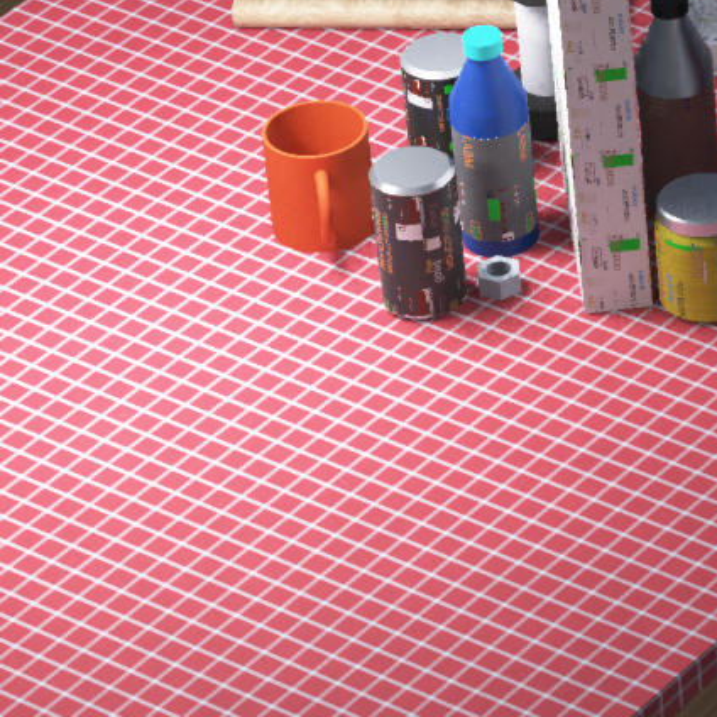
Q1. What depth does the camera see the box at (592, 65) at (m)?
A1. roughly 4.63m

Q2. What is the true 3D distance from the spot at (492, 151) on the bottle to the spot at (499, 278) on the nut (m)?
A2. roughly 0.1m

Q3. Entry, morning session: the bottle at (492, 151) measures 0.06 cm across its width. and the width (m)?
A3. It looks closer to 0.06m, so I'd double-check that 0.06 cm.

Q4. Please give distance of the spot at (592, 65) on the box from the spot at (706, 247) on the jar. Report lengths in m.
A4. roughly 0.17m

